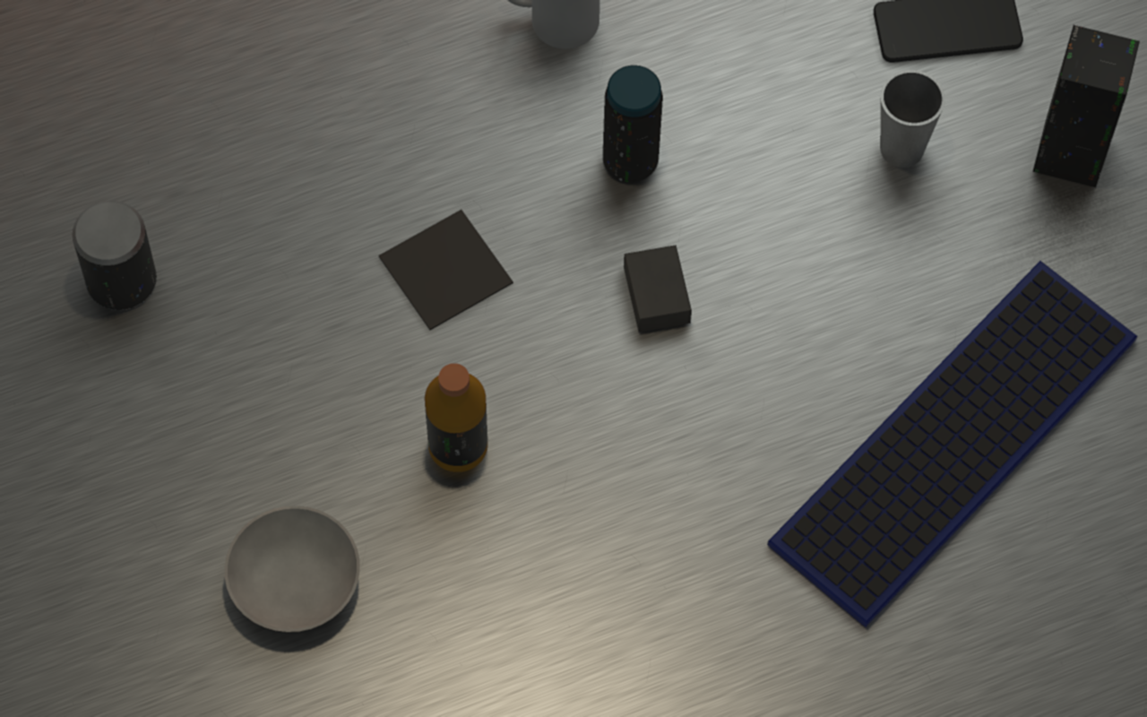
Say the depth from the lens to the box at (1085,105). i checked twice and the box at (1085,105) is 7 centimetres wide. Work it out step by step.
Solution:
True span ≈ 7.0 cm (given)
Opposite edges: (1052, 96), (1119, 116)
Apparent span = √((1119 - 1052)² + (116 - 96)²) = 70 px
Focal length ≈ 3060 px
Depth = focal length · true span / apparent span = 3060 · 7.0 / 70 = 306.0 cm
